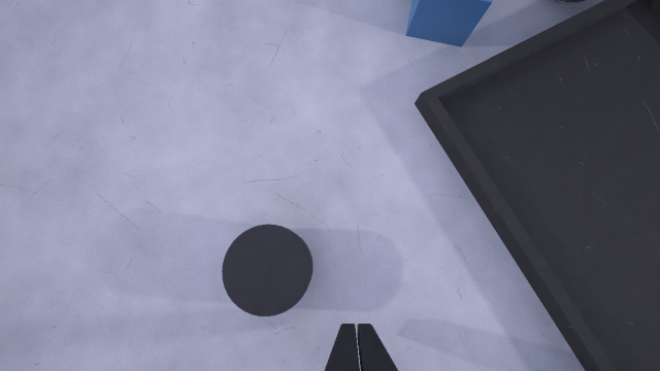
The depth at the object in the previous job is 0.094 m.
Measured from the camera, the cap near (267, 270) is 0.14 m away.
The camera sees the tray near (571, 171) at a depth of 0.17 m.
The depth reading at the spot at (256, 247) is 0.14 m.
